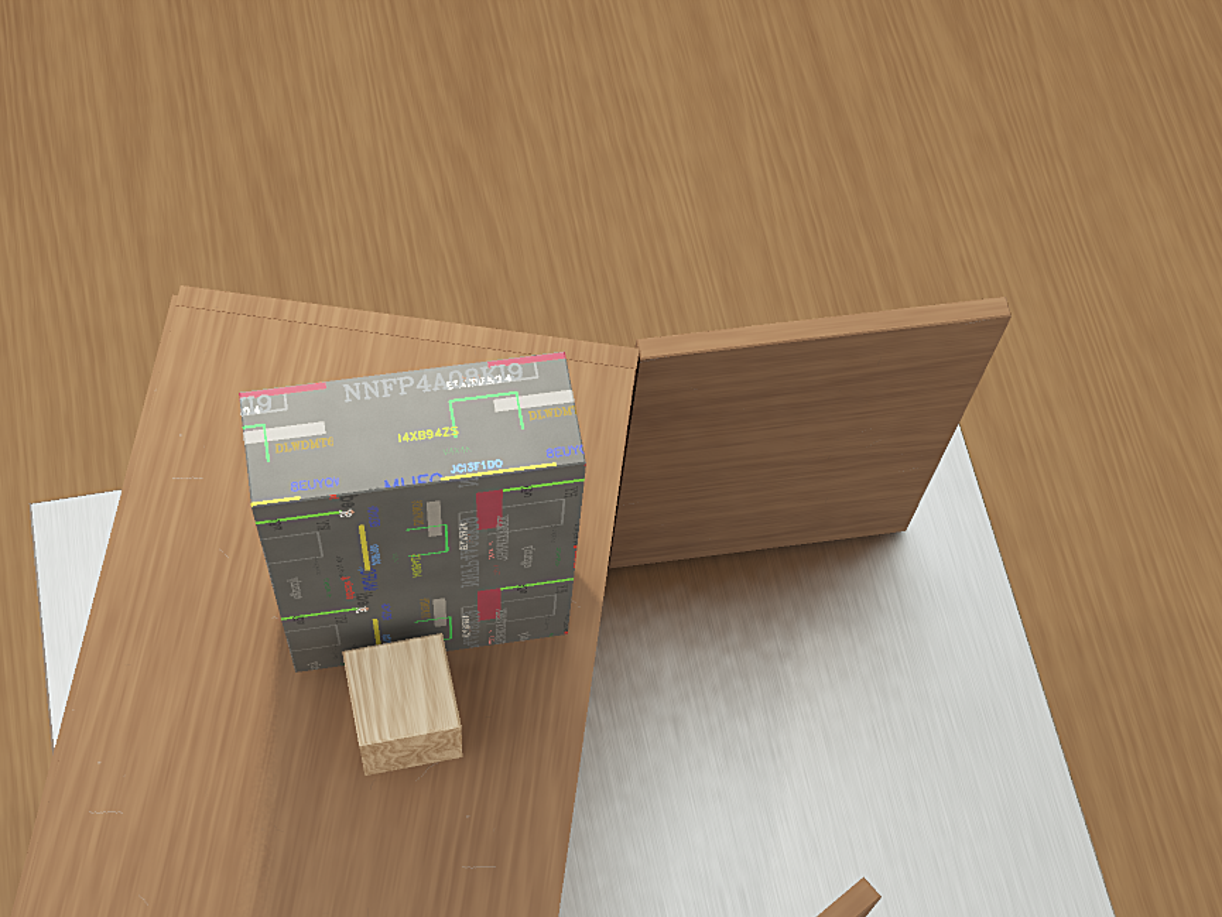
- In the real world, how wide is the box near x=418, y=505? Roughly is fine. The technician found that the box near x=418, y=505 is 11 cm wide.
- The answer is 11 cm.
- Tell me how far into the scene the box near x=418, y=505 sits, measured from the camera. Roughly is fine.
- The camera is 63 cm from the box near x=418, y=505.
